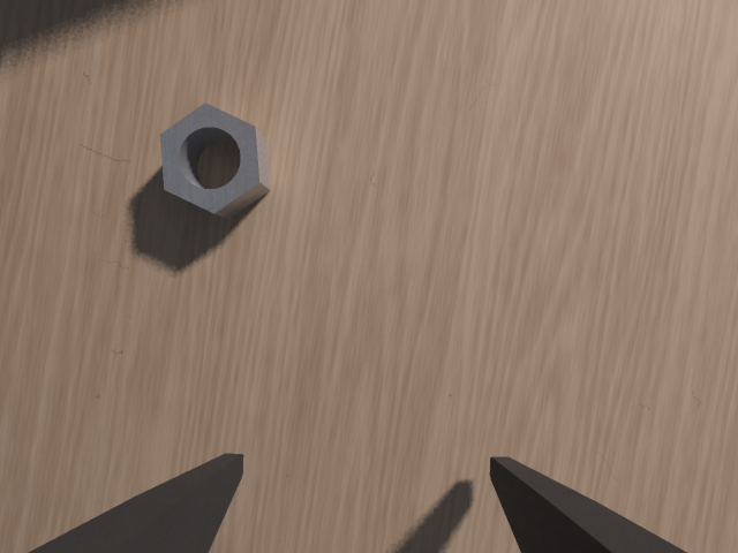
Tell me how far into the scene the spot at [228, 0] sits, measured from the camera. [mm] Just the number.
149
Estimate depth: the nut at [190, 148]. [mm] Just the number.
142
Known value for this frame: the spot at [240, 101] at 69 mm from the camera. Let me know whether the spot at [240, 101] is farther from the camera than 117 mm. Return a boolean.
false
